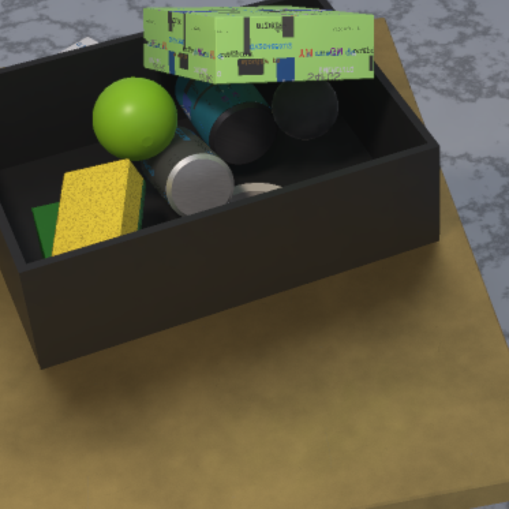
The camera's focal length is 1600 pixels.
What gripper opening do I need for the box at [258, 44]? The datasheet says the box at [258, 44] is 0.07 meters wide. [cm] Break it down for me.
Actual size ~ 7.0 cm (your figure)
No estimate is needed, so the answer is 7.0 cm.
